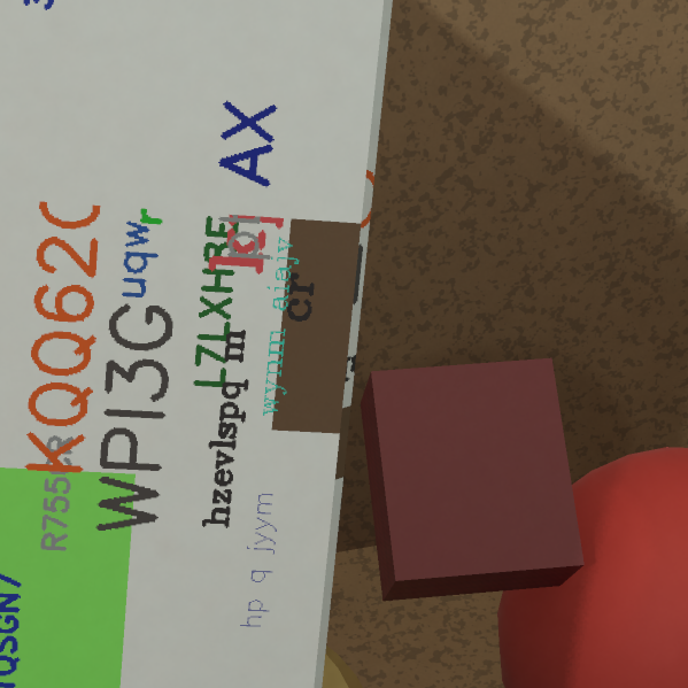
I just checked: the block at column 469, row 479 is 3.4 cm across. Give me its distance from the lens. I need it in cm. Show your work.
Actual size = 3.4 cm, as given
Edge pixels: (370, 489), (567, 467)
Size in pixels = sqrt((567 - 370)**2 + (489 - 467)**2) = 198 px
Focal length ~ 1650 px
Depth = focal length * actual size / size in pixels = 1650 * 3.4 / 198 = 28.3 cm
